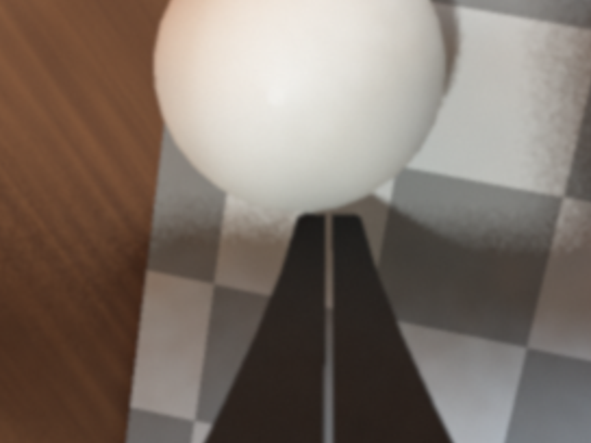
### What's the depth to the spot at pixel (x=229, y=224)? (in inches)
6.4

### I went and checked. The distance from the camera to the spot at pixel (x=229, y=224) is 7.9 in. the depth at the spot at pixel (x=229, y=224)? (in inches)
7.9

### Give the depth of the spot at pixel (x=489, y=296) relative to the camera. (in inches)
7.8

